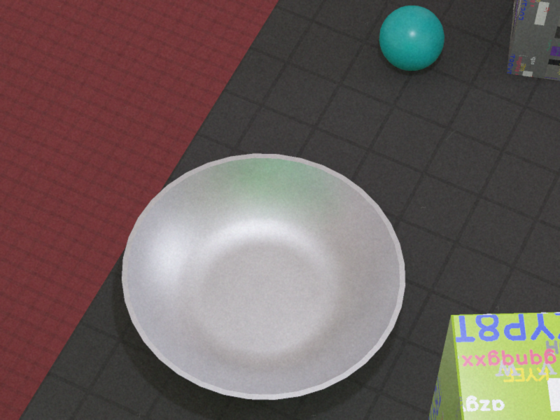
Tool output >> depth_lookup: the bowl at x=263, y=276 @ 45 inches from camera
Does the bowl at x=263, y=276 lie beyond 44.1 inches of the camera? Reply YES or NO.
YES.

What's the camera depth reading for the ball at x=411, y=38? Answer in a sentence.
The camera is separated from the ball at x=411, y=38 by 47.2 inches.

